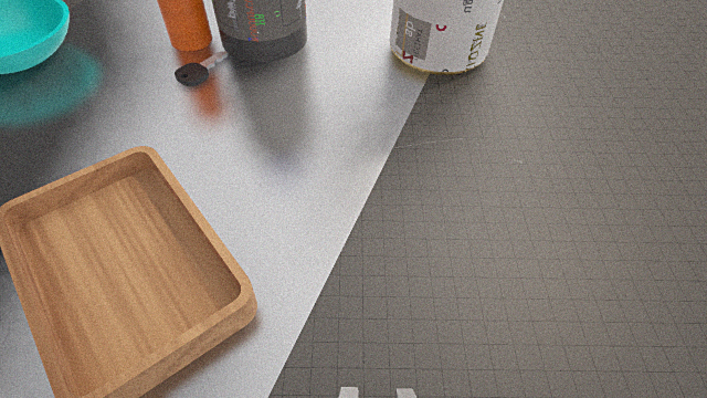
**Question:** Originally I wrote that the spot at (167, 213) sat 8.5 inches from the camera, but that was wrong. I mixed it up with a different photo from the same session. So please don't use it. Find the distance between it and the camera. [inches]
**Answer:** The distance from the camera to the spot at (167, 213) is 7.9 inches.

